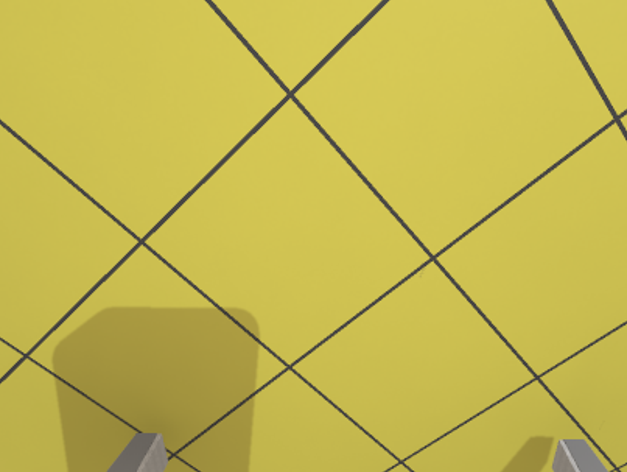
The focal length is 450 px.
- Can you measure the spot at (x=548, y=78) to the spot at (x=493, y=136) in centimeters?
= 1.3
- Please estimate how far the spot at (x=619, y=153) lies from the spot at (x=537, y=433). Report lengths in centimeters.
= 7.3
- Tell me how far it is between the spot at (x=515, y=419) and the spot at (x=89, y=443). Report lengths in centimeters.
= 11.1
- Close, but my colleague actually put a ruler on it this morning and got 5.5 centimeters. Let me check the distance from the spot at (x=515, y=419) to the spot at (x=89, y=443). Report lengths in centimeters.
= 5.5
